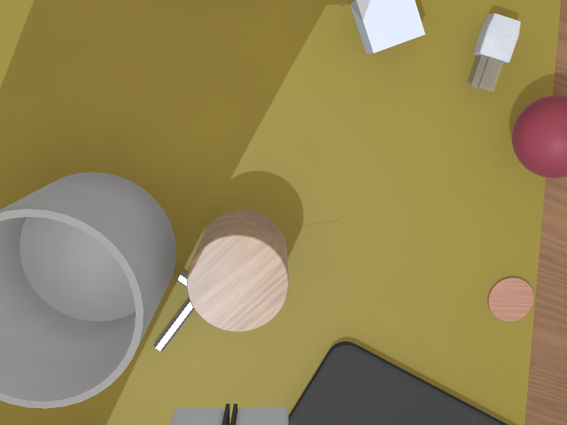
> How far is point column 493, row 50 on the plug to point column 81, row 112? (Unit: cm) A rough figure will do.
About 20 cm.
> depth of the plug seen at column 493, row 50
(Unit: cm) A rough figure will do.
About 32 cm.
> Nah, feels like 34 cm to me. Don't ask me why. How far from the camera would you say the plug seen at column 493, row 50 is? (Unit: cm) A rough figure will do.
About 32 cm.
